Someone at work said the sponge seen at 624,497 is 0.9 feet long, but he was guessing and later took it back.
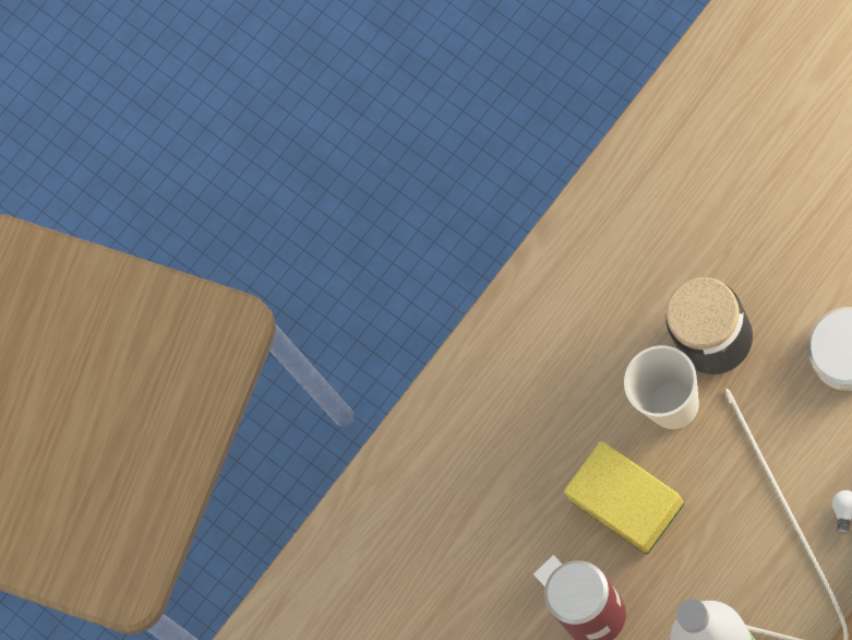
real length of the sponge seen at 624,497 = 0.4 feet
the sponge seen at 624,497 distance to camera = 13 feet
